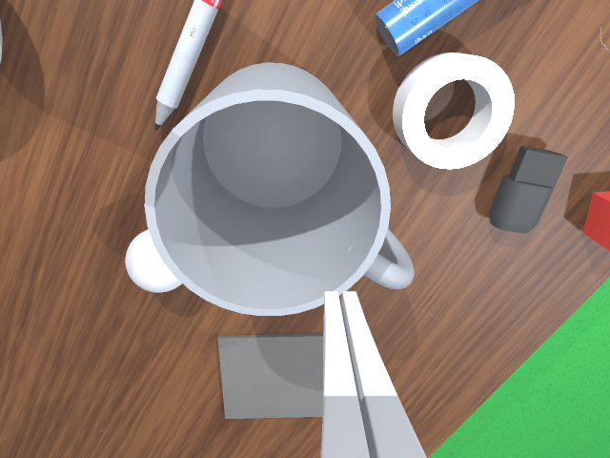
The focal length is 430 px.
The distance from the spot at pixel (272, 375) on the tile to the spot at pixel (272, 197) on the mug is 0.129 m.
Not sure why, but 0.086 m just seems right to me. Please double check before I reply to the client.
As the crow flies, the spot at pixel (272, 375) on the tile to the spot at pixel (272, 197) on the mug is 0.129 m.
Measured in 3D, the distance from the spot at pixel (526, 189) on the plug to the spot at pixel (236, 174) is 0.151 m.
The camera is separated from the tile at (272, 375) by 0.286 m.
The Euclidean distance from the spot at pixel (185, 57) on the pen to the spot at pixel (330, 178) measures 0.091 m.
